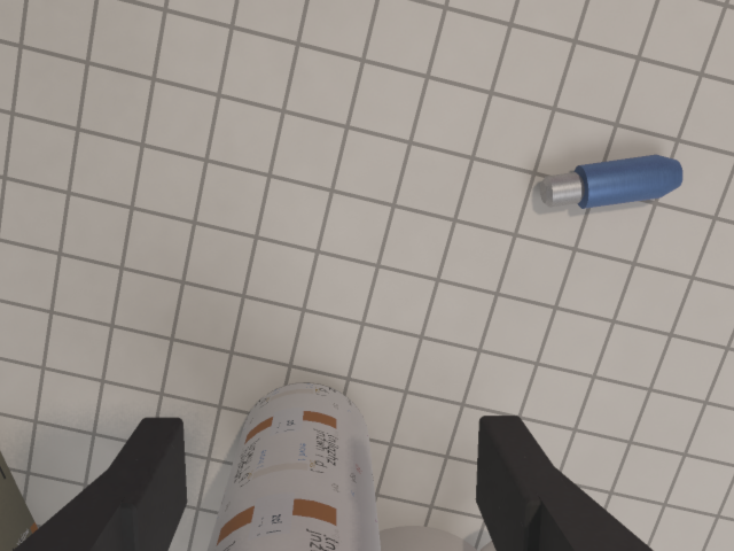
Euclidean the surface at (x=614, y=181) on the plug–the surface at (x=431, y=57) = 8 centimetres
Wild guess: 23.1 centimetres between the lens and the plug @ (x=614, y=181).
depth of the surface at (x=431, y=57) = 24.5 centimetres
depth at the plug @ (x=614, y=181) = 24.2 centimetres
